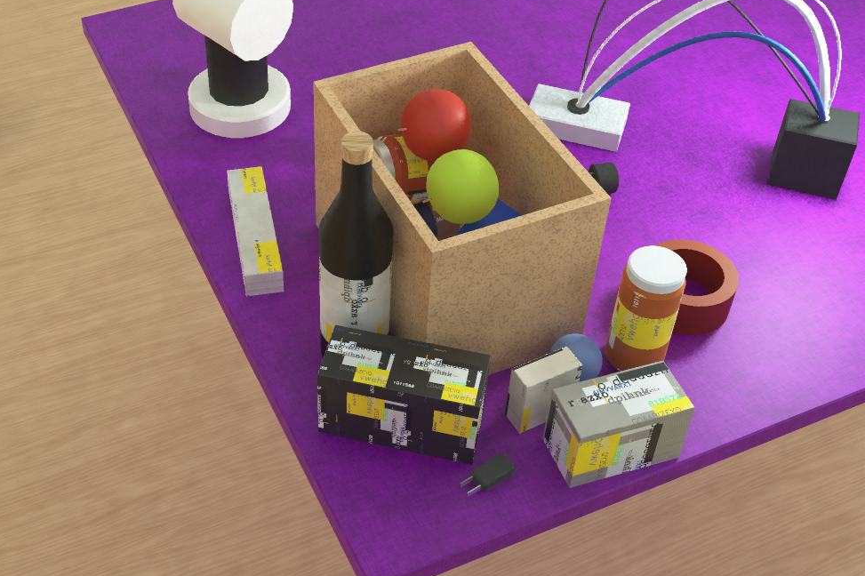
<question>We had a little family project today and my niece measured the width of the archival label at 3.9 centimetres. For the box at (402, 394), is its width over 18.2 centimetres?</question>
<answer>No</answer>
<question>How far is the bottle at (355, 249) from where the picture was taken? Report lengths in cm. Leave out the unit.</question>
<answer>118</answer>
